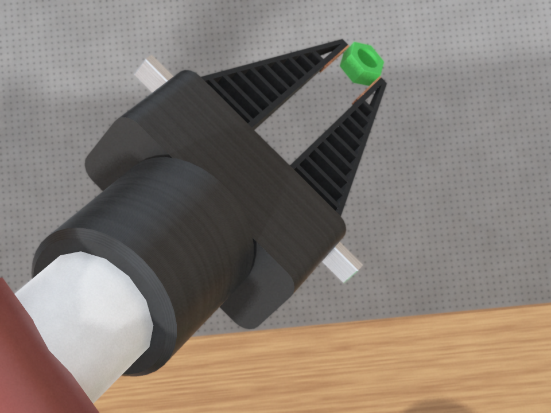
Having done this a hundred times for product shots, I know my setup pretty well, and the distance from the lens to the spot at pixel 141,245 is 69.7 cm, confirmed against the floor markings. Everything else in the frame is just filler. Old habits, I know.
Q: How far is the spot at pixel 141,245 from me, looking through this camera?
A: 69.7 cm
